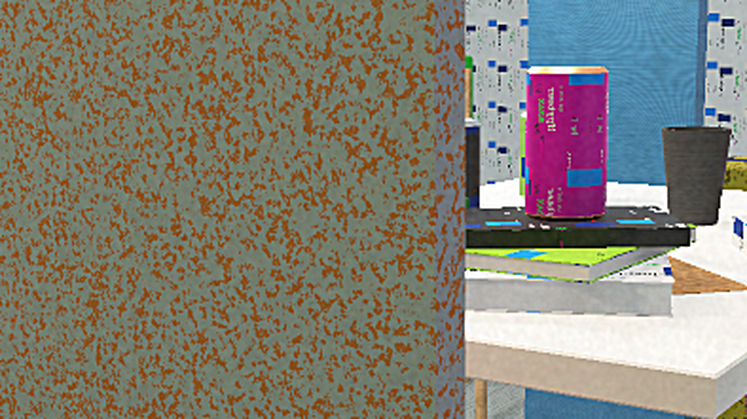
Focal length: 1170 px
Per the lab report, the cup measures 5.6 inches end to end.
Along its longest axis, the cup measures 5.6 inches.
